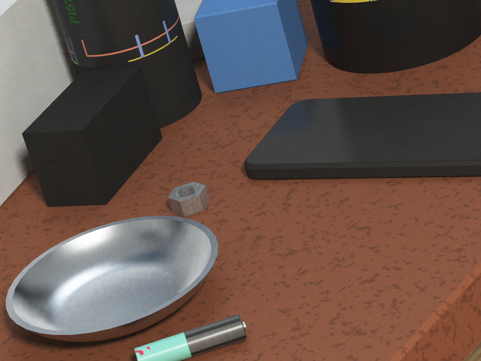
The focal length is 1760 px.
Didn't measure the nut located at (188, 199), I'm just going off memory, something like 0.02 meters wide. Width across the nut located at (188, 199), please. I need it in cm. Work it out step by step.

Distance ≈ 81.5 cm
Edge pixels: (170, 205), (207, 193)
Size in the image = sqrt((207 - 170)^2 + (205 - 193)^2) = 39 px
Real size = distance * size in the image / focal length = 81.5 * 39 / 1760 = 1.8 cm
